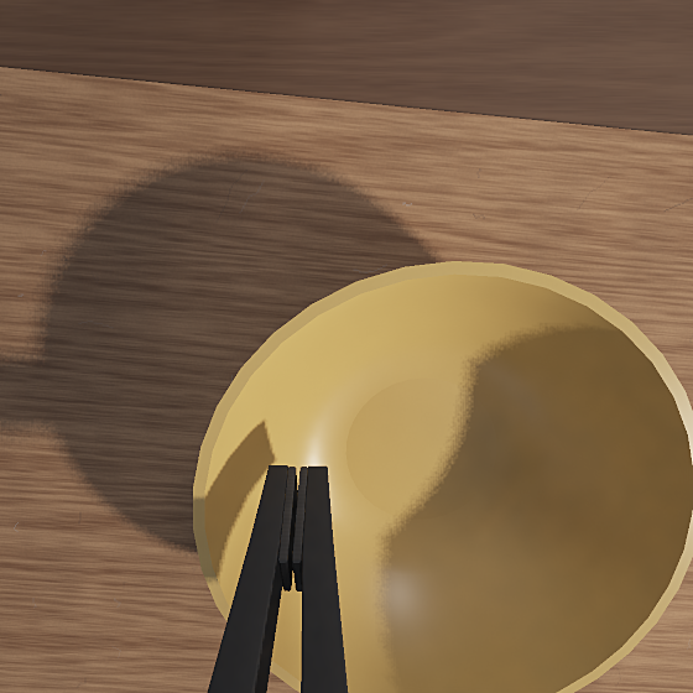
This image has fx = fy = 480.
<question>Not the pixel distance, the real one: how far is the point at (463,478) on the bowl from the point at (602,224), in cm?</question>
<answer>Estimated: 9.5 cm.</answer>
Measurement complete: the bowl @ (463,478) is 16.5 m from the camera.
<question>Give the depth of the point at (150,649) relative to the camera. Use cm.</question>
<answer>Maybe 18.2 cm.</answer>
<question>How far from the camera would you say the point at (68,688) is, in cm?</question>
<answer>About 18.5 cm from the camera.</answer>
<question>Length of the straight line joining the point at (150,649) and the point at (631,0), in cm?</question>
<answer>Roughly 27.3 cm.</answer>
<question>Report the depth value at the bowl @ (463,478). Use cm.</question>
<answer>About 16.5 cm, going by the photo. Is 16.5 m a typo?</answer>
